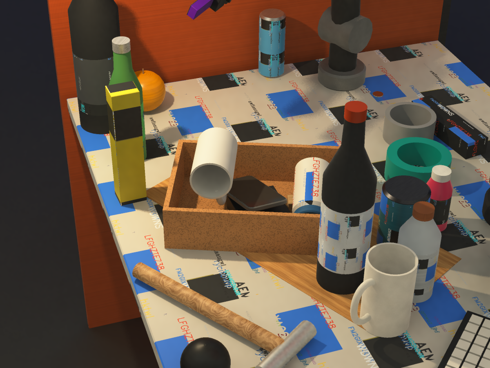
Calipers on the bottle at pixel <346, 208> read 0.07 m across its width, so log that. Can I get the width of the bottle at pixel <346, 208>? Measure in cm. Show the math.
True size = 7.0 cm (as stated)
There's nothing to calculate: the width is 7.0 cm.
